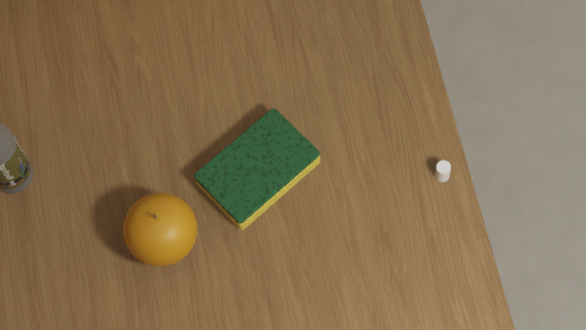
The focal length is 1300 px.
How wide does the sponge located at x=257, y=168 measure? Approx. 0.08 m
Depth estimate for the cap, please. Approx. 1.36 m
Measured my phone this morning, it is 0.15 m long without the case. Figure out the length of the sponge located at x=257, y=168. Approx. 0.12 m
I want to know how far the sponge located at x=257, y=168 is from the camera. Approx. 1.36 m
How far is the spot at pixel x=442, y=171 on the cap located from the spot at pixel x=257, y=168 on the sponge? Approx. 0.19 m
